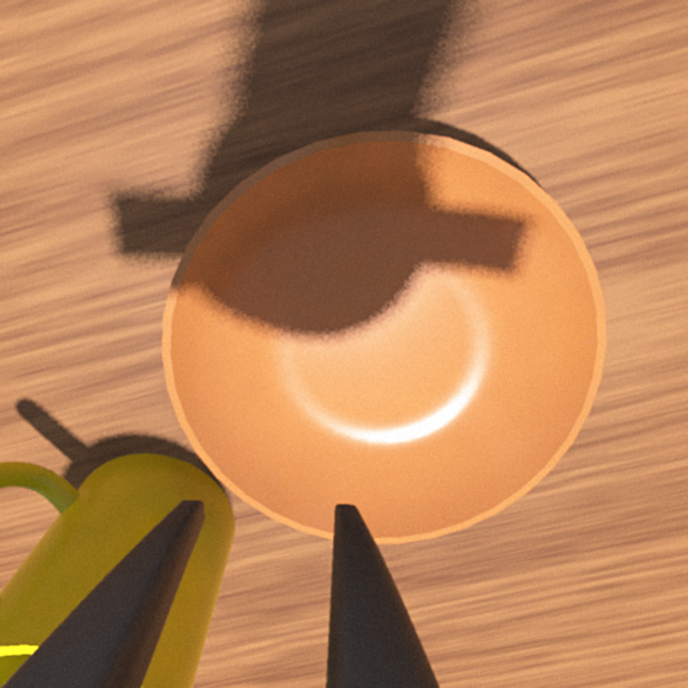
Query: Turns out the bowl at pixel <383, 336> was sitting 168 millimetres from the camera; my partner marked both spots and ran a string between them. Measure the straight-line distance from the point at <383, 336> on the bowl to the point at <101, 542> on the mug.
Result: 97 millimetres
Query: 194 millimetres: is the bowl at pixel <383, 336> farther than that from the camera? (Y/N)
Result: N
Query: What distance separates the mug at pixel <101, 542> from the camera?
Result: 146 millimetres
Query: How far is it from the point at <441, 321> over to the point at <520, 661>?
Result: 149 millimetres
